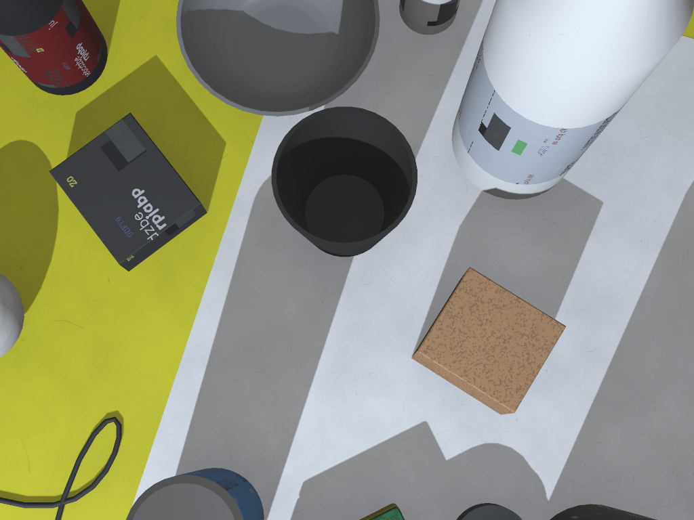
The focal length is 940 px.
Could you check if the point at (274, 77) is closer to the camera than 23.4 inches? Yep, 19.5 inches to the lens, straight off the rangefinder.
Yes
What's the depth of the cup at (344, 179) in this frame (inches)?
Approximately 19.1 inches
